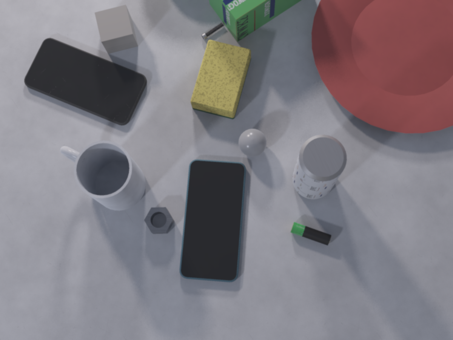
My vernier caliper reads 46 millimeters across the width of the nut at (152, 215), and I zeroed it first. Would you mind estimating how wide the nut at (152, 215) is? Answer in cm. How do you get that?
True span ≈ 4.6 cm, as given
So the width is 4.6 cm.
